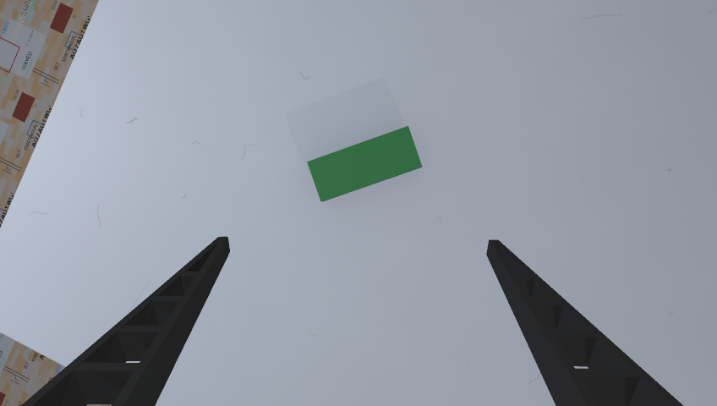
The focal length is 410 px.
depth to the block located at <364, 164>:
0.234 meters
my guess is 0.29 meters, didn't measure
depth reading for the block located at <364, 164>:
0.234 meters
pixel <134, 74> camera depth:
0.256 meters
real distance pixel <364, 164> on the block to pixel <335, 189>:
0.022 meters
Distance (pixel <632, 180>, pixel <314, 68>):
0.197 meters
